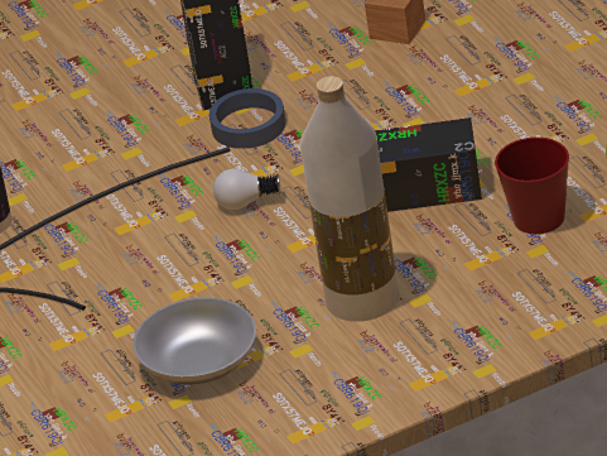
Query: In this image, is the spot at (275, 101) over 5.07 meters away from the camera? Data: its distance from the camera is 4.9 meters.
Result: no
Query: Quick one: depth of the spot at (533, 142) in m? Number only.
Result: 4.68
